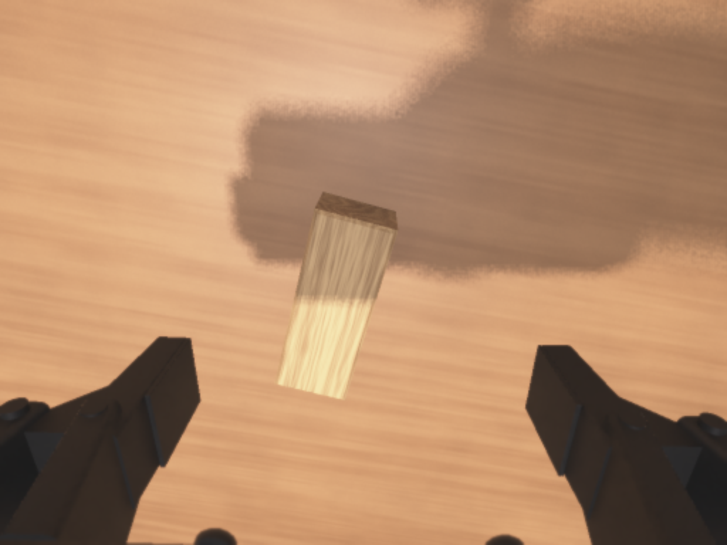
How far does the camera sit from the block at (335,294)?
6.9 inches
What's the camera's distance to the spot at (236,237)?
7.8 inches
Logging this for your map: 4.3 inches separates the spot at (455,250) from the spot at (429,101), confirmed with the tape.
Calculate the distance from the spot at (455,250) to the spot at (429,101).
4.3 inches
